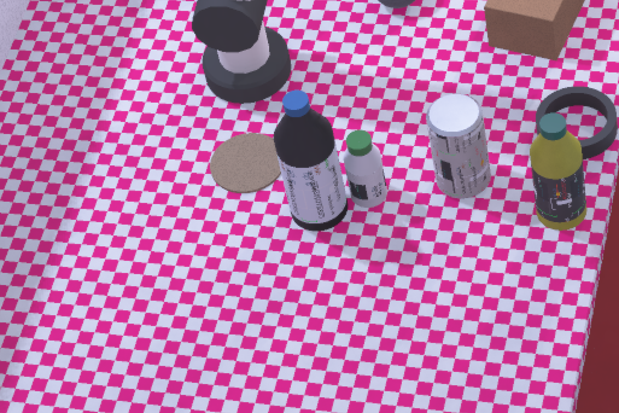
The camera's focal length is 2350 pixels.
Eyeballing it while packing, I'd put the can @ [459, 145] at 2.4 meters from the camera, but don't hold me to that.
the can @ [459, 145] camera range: 2.72 meters
